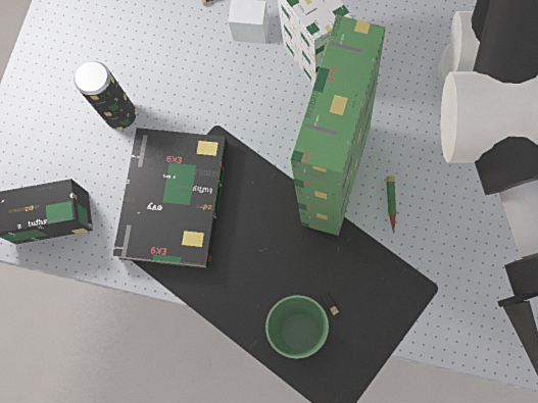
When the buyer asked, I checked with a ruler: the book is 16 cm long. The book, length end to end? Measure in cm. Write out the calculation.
Real size ≈ 16.0 cm (as stated)
No estimate is needed, so the answer is 16.0 cm.
